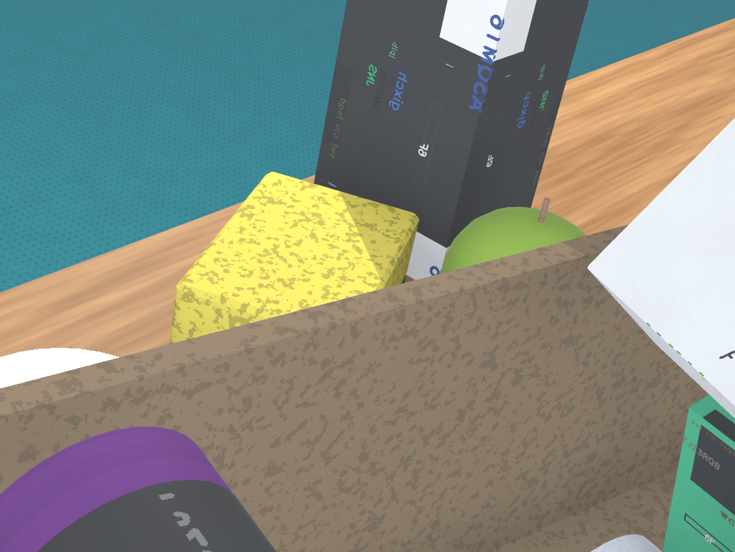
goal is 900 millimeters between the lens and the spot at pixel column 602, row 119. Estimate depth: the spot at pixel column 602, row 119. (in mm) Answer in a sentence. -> It's about 786 millimeters away.
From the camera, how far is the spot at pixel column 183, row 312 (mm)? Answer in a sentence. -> It's about 493 millimeters away.
